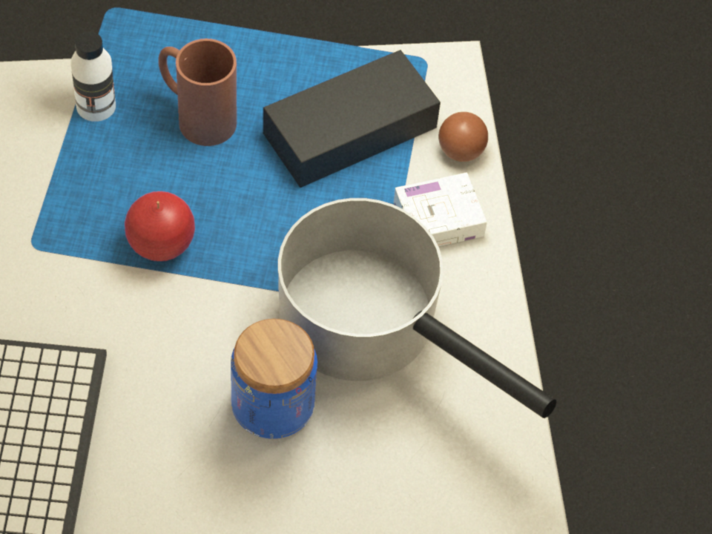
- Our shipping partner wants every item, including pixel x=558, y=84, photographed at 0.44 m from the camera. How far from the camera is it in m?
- Around 2.85 m.
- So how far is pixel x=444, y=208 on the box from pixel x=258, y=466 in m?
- Around 0.36 m.
